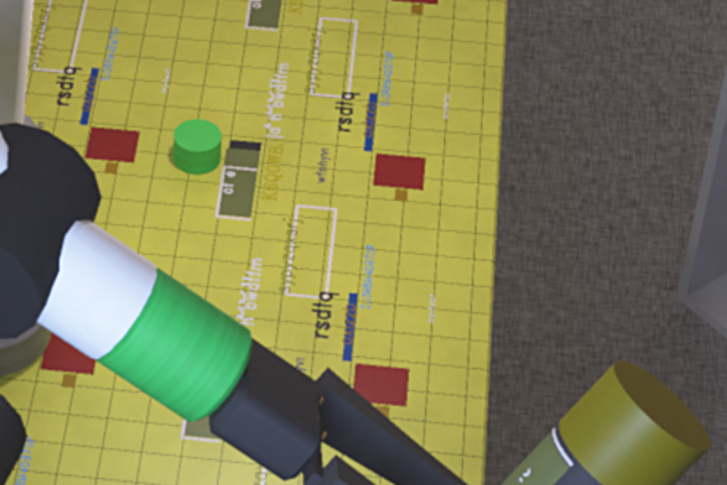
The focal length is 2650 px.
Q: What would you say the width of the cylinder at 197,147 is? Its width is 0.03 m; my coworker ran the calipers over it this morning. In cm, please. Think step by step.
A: Real span = 3.0 cm (from the question)
No estimate is needed, so the answer is 3.0 cm.
